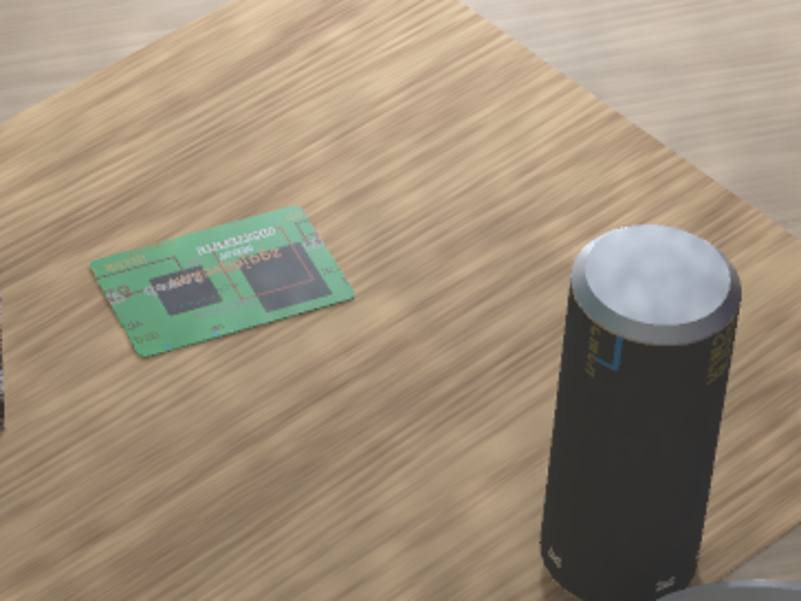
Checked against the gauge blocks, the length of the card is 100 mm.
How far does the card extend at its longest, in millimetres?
100 mm.
